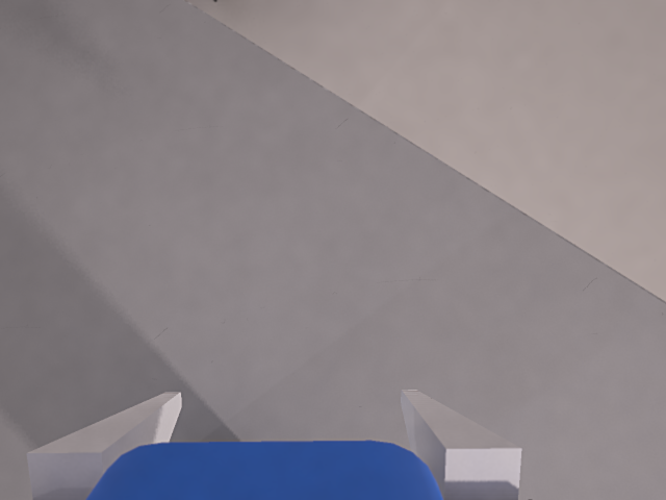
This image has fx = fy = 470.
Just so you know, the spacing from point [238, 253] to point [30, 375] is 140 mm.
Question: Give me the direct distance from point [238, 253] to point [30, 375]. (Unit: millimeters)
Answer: 140 mm

